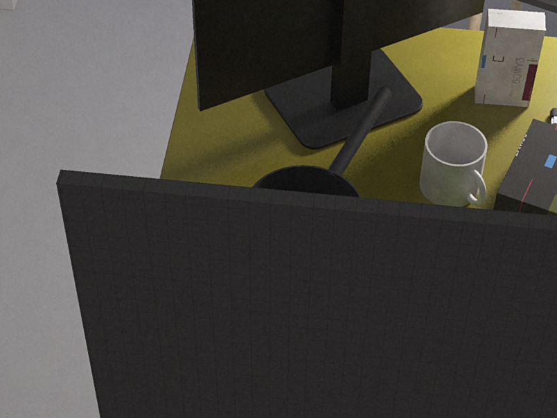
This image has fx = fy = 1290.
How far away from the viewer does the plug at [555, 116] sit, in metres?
About 2.04 meters
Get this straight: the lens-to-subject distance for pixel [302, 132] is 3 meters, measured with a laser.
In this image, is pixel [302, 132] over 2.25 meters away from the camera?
Yes
